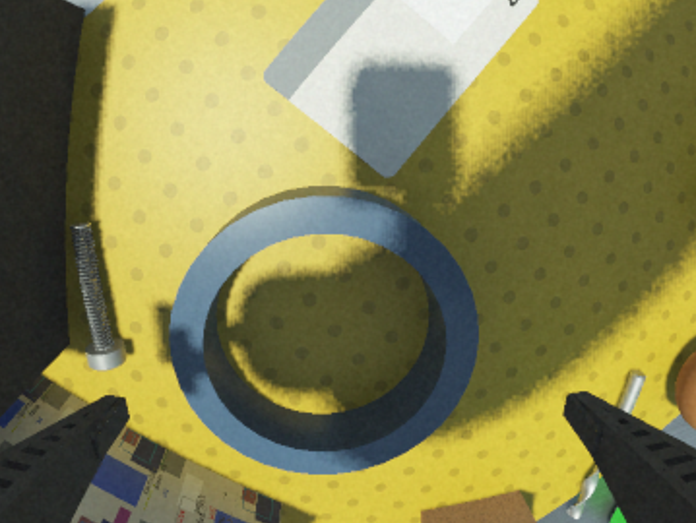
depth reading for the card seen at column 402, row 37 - 142mm
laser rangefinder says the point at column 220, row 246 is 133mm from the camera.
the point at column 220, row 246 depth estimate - 133mm
